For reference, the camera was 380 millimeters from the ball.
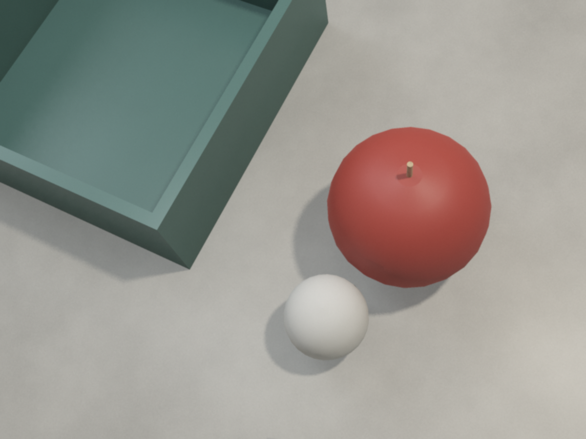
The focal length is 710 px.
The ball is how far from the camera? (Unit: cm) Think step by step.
Distance from the camera = 38.0 cm (as stated)
There's nothing to calculate: the depth is 38.0 cm.
